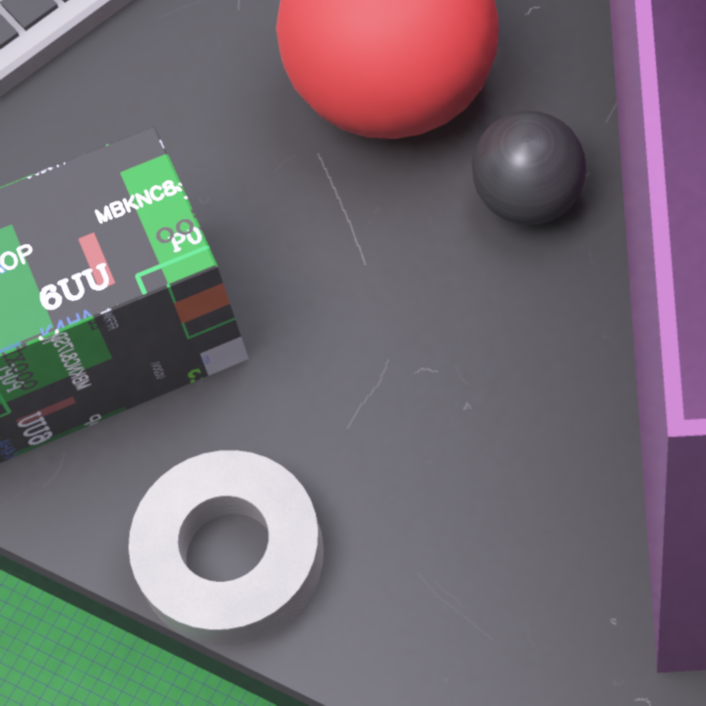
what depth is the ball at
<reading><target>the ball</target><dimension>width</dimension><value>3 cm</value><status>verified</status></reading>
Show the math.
Physical size = 3.0 cm (your figure)
Opposite edges: (472, 167), (585, 167)
Size in the image = 585 - 472 = 113 px
Focal length ≈ 2470 px
Depth = focal length * physical size / size in the image = 2470 * 3.0 / 113 = 65.6 cm
